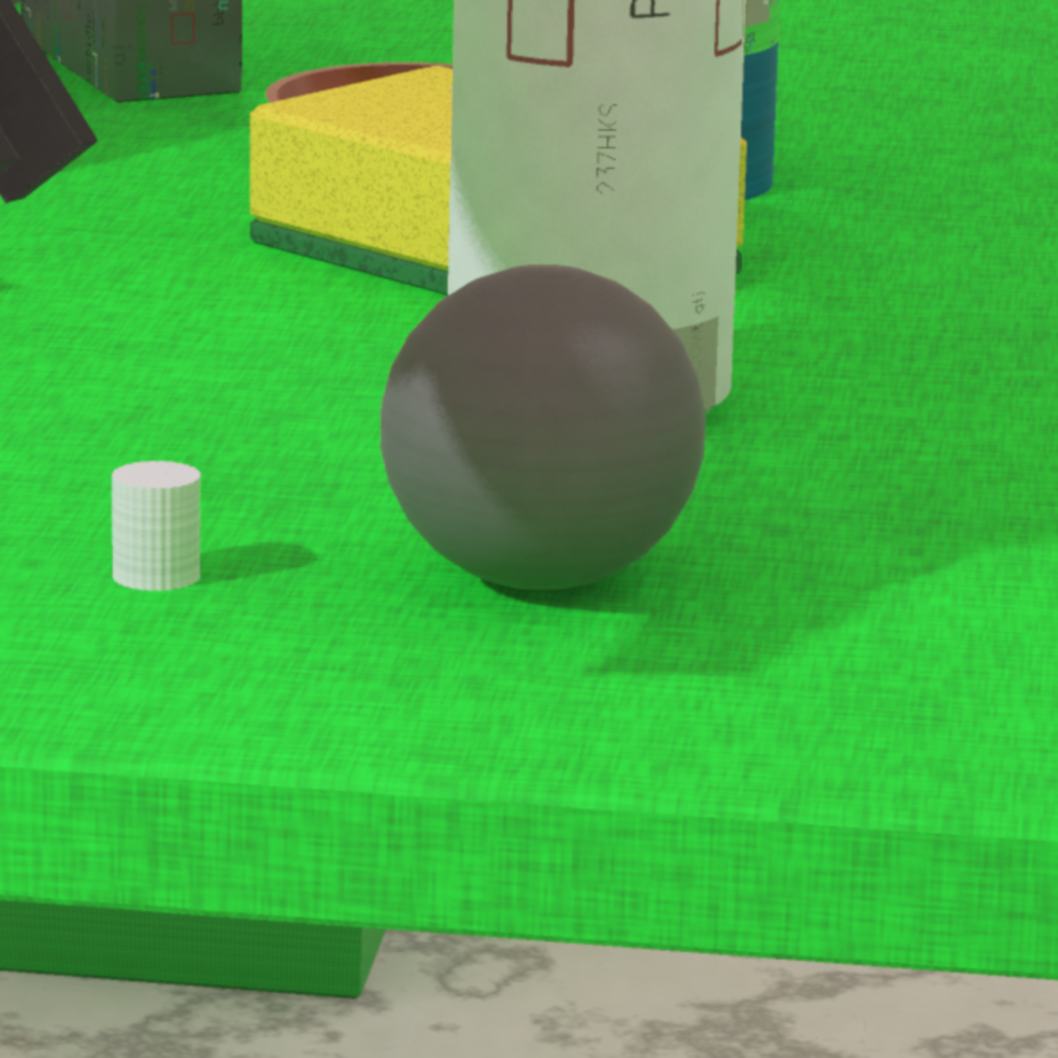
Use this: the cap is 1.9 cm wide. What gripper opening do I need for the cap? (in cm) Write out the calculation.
True span ≈ 1.9 cm (your figure)
So the width is 1.9 cm.
